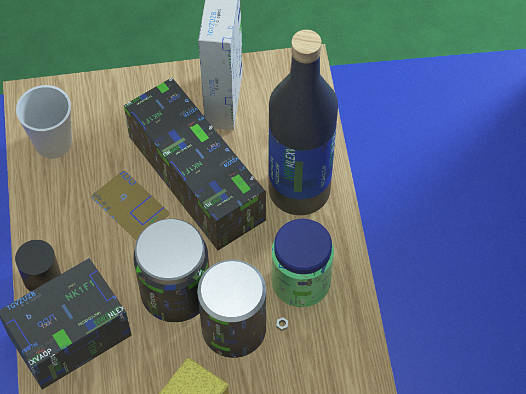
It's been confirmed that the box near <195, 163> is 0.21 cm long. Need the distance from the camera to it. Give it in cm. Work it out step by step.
0.21 cm can't be right, so I'll go by the picture.
Real size ≈ 20.9 cm
Edge pixels: (143, 94), (249, 230)
Size in the image = sqrt((249 - 143)^2 + (230 - 94)^2) = 172 px
Focal length ≈ 1250 px
Depth = focal length * real size / size in the image = 1250 * 20.9 / 172 = 151.9 cm
